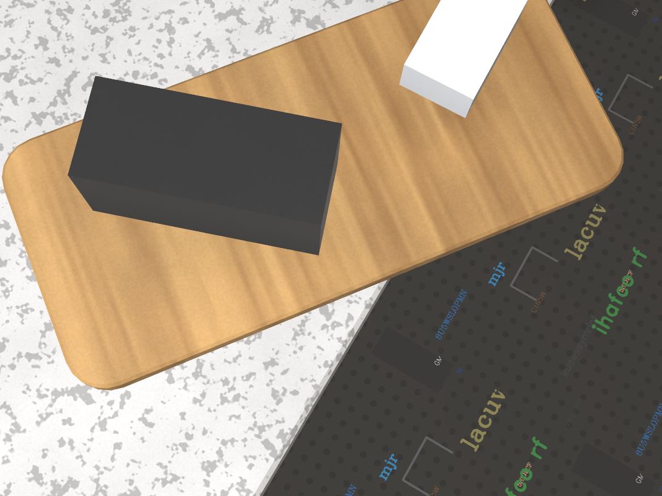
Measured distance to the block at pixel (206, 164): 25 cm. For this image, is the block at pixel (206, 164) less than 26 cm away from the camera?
yes
